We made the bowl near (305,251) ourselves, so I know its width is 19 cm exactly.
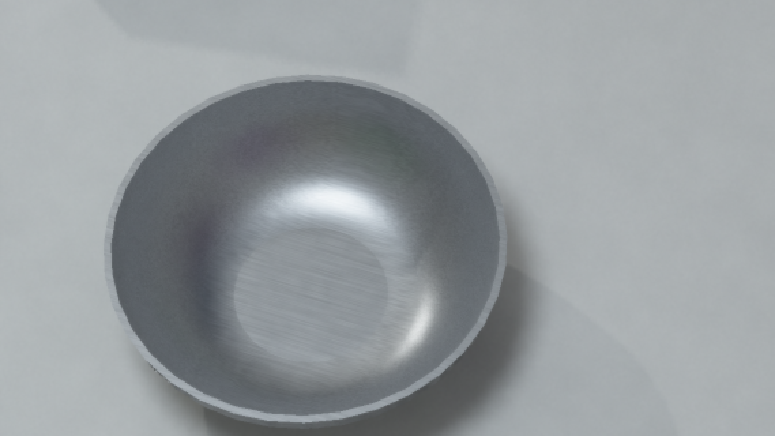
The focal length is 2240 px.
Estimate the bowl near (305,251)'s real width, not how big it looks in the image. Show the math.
Physical size = 19.0 cm (as stated)
There's nothing to calculate: the width is 19.0 cm.
